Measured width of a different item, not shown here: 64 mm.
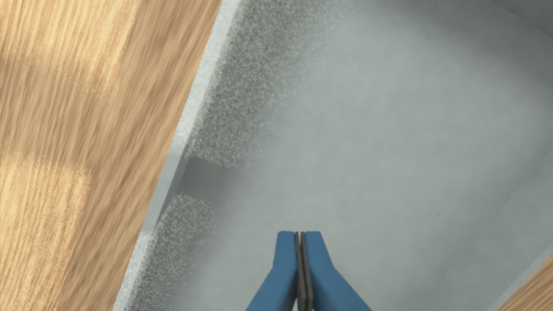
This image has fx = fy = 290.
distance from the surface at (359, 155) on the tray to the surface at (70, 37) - 141 mm
